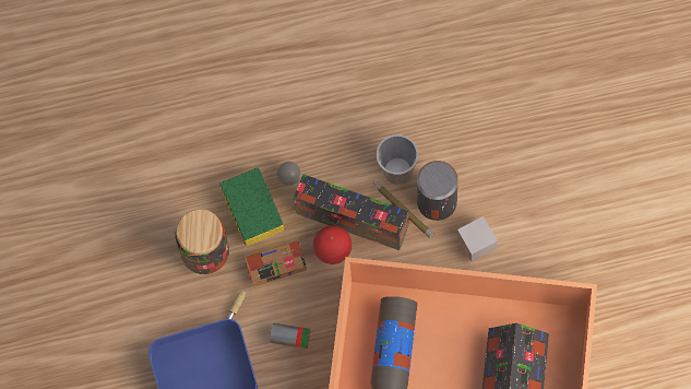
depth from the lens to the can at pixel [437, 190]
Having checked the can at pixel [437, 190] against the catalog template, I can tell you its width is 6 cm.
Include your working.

Physical size = 6.0 cm (from the question)
Opposite edges: (417, 190), (456, 190)
Size in pixels = 456 - 417 = 39 px
Focal length ≈ 2510 px
Depth = focal length · physical size / size in pixels = 2510 · 6.0 / 39 = 386.2 cm
